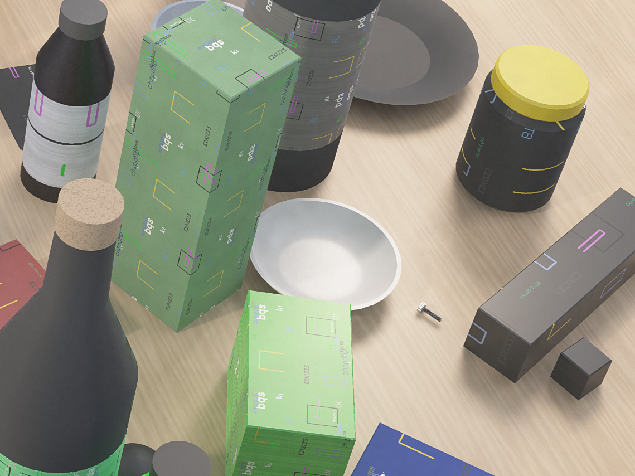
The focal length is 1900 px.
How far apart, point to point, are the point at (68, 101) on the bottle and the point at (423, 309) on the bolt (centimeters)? 27.6 centimeters
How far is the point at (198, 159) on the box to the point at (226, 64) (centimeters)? 6.1 centimeters
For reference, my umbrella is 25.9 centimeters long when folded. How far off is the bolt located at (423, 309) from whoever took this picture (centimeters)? 128.6 centimeters
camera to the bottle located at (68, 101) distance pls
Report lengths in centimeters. 122.8 centimeters
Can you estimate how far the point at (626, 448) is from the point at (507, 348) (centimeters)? 10.1 centimeters
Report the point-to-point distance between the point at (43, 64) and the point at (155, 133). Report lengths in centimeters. 11.8 centimeters
